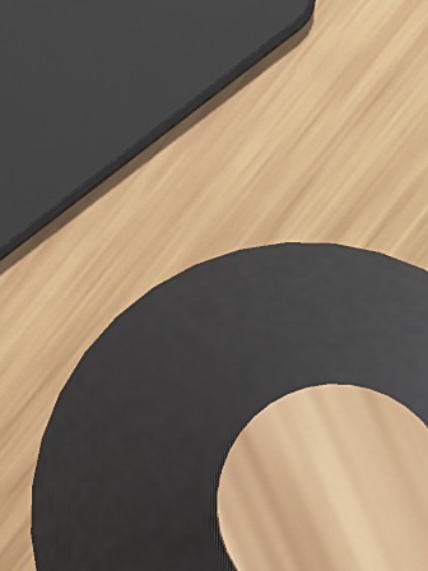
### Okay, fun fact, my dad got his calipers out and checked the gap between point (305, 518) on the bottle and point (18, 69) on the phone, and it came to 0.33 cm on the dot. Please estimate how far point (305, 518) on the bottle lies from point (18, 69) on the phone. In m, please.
I think there's been a mix-up: it looks like 0.33 m, not 0.33 cm.

